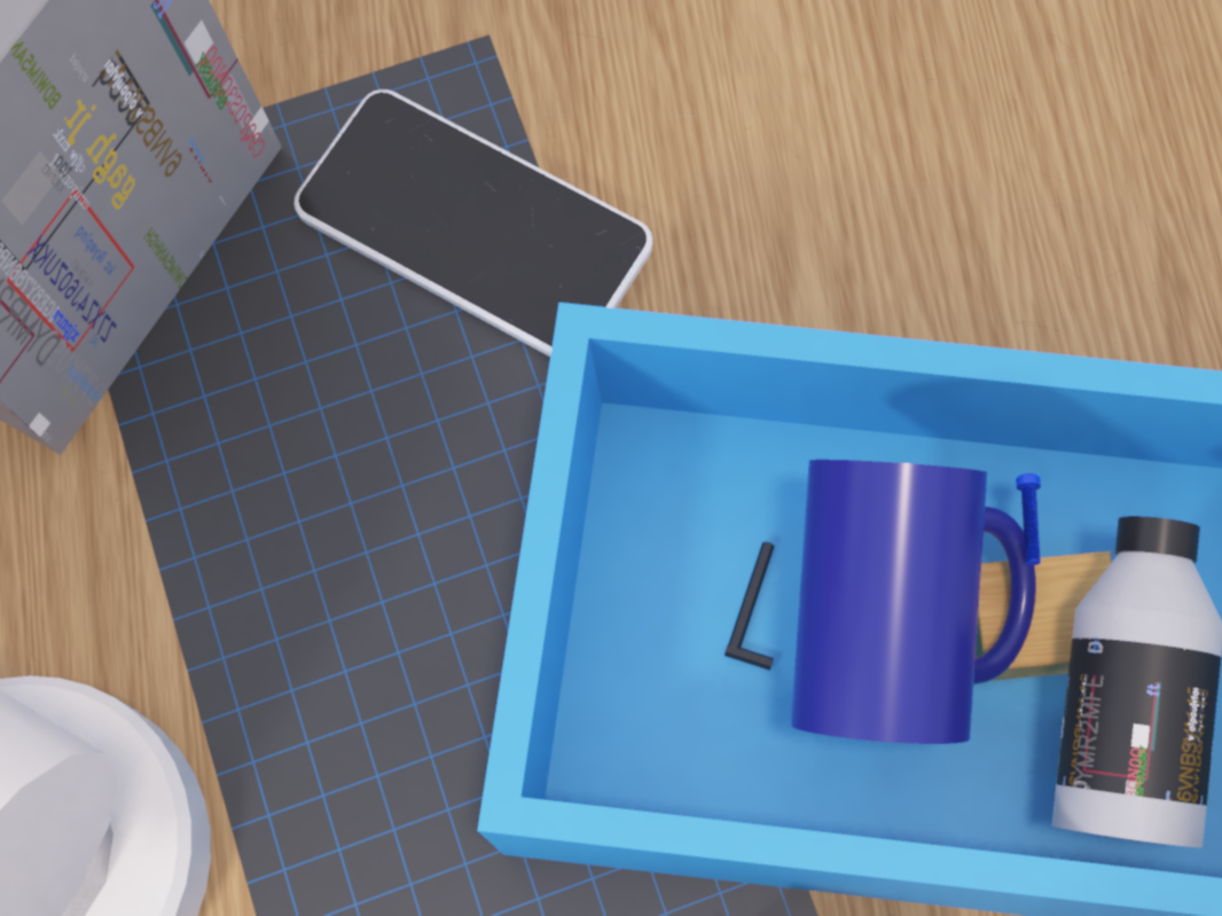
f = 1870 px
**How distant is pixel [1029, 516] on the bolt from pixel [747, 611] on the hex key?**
approximately 11.8 cm

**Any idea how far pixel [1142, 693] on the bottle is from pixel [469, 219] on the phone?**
approximately 34.4 cm

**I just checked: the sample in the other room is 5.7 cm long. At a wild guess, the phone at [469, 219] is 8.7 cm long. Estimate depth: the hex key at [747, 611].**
approximately 74.1 cm

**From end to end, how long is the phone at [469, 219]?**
approximately 14.5 cm

